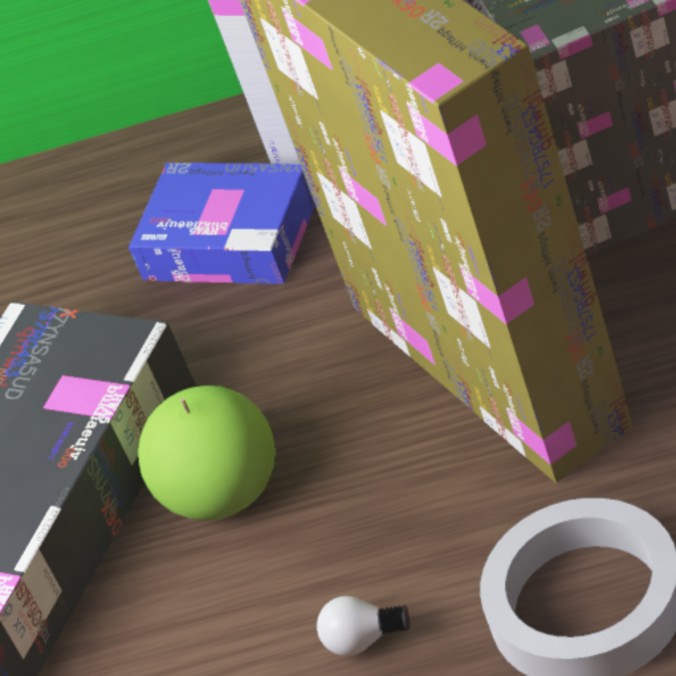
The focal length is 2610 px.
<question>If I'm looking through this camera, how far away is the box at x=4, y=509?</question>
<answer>1.41 metres.</answer>
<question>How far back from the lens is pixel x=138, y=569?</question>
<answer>1.43 metres.</answer>
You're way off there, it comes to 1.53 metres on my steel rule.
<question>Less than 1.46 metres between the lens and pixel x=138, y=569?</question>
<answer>No.</answer>
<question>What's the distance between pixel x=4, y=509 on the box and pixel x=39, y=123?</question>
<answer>0.5 metres.</answer>
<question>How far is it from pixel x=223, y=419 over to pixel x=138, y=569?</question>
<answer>0.11 metres.</answer>
